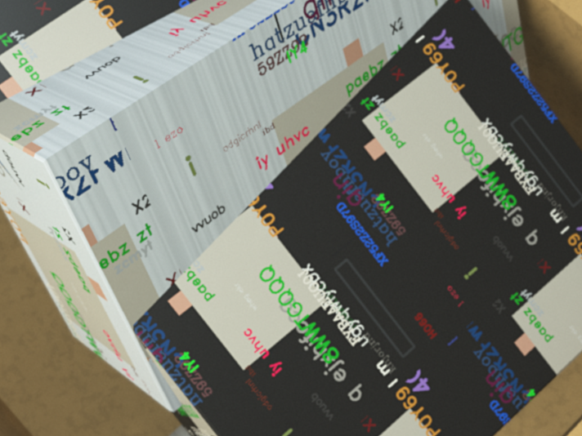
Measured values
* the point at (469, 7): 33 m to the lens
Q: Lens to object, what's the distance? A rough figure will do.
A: Roughly 33 cm. The 33 m figure must have the wrong number or unit.
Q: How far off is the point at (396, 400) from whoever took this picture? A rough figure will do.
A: 30 cm.
